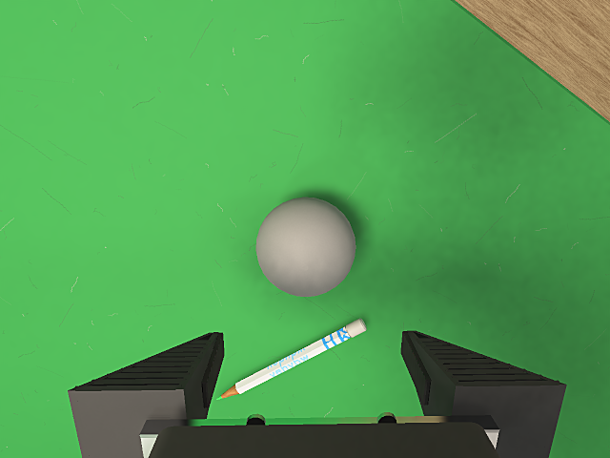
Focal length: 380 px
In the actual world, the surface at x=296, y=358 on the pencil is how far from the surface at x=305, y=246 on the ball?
Just about 4.5 in.
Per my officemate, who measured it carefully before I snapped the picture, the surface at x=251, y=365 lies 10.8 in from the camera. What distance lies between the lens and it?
The camera is 10.8 in from the surface at x=251, y=365.
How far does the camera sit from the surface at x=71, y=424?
11.6 in.
